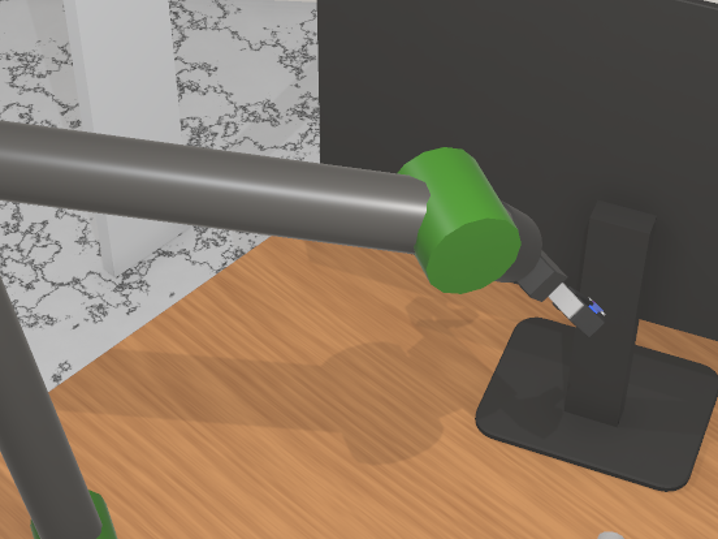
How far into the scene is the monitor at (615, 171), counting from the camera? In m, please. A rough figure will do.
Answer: 1.55 m
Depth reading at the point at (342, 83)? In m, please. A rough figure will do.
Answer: 1.6 m
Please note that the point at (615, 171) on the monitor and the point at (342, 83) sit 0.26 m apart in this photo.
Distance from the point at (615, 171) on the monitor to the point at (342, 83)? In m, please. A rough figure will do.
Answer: 0.26 m
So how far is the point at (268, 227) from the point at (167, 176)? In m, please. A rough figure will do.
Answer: 0.07 m
